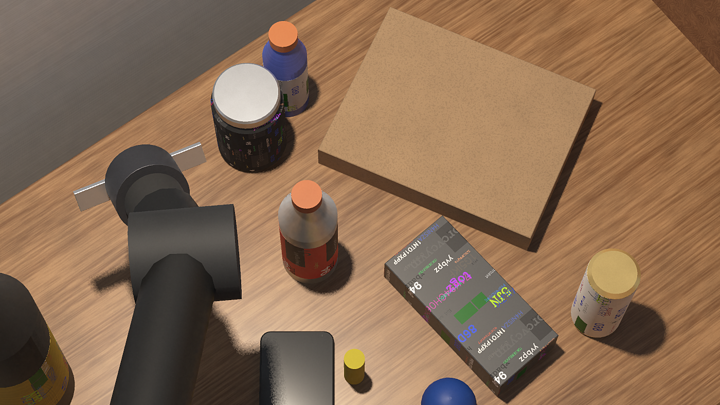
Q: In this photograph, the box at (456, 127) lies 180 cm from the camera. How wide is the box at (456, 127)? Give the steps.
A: Distance: about 180.0 cm, as given
Edges: (352, 82), (562, 170)
Span in pixels = sqrt((562 - 352)^2 + (170 - 82)^2) = 228 px
Focal length: about 1660 px
Actual span = distance * span in pixels / focal length = 180.0 * 228 / 1660 = 24.7 cm
